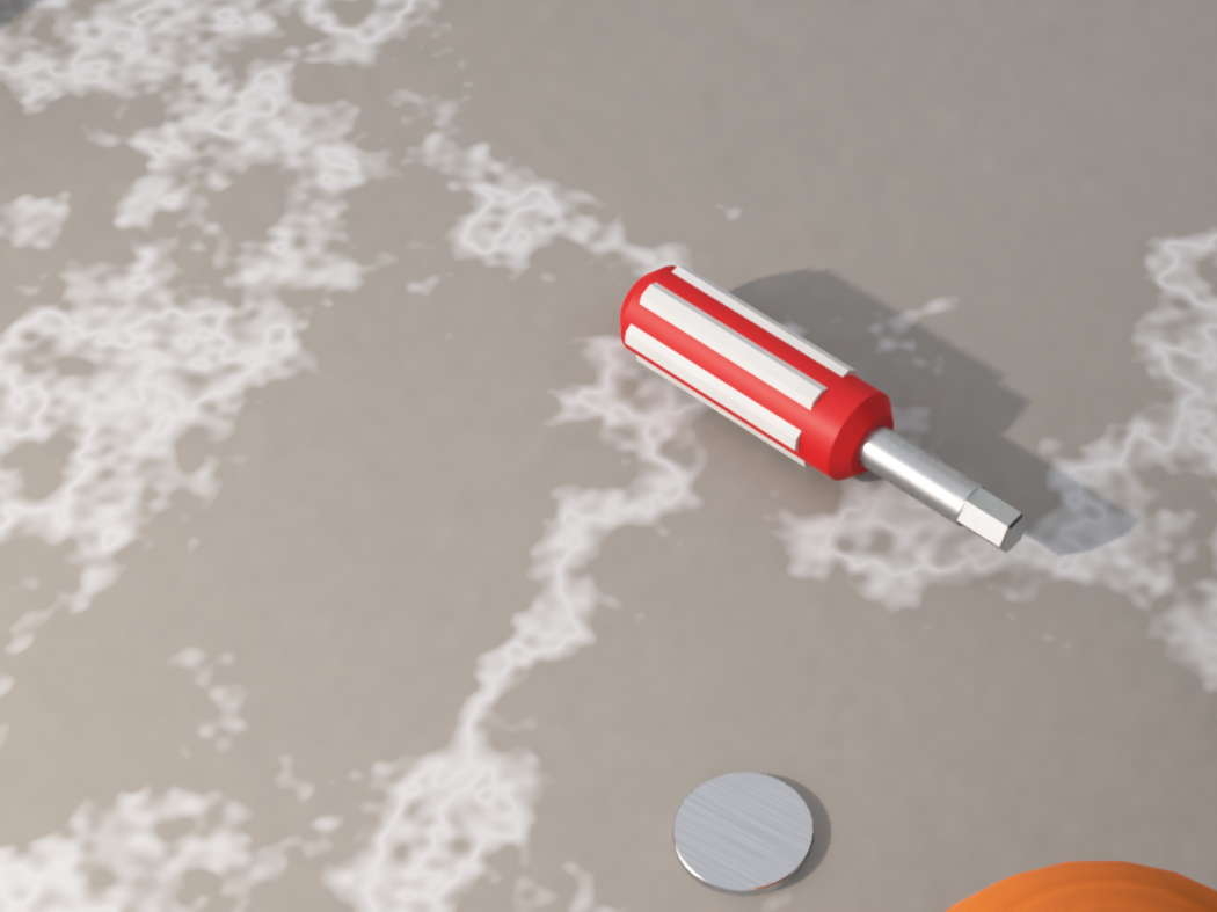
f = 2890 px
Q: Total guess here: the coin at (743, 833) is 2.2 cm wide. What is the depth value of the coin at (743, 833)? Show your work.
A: True size: about 2.3 cm
Endpoints: (672, 833), (813, 833)
Size in pixels = 813 - 672 = 141 px
Distance from the camera = focal length * true size / size in pixels = 2890 * 2.3 / 141 = 47.1 cm
